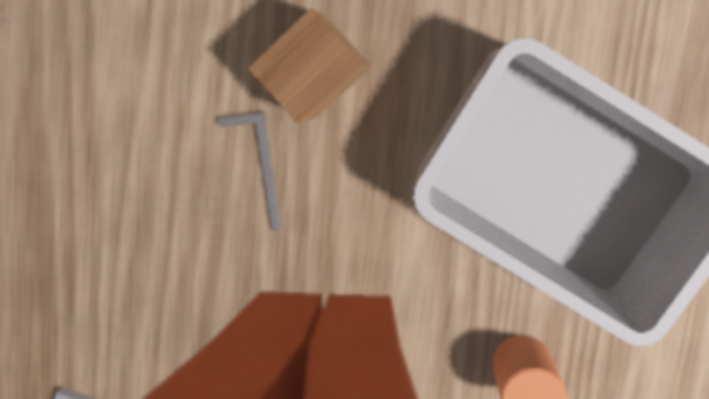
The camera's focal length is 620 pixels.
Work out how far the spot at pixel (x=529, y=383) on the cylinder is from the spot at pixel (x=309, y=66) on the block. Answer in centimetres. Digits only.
24.2
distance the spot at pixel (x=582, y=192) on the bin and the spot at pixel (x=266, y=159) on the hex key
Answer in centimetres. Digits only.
22.1
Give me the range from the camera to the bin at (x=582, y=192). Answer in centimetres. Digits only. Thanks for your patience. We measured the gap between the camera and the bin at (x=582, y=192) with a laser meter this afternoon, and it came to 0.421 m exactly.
42.1
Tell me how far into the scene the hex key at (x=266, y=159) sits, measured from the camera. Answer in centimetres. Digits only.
44.1
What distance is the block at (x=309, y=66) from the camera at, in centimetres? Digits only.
36.9
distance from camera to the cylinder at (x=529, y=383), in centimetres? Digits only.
39.8
